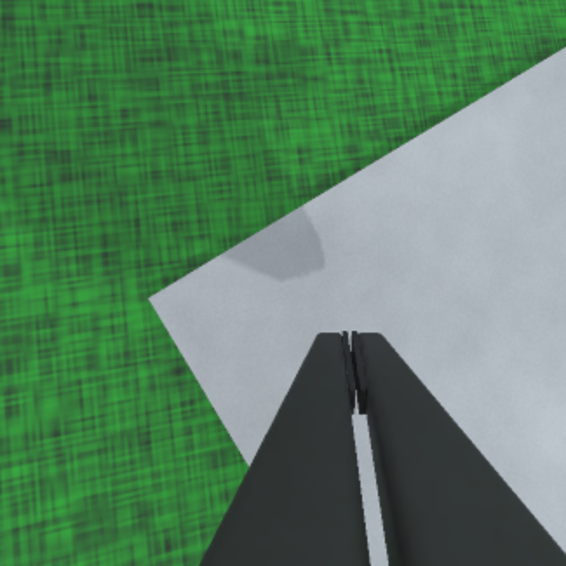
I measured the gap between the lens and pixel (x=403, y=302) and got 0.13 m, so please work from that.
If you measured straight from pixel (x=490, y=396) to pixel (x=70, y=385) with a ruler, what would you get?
0.124 m
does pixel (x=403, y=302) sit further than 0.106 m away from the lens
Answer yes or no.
yes
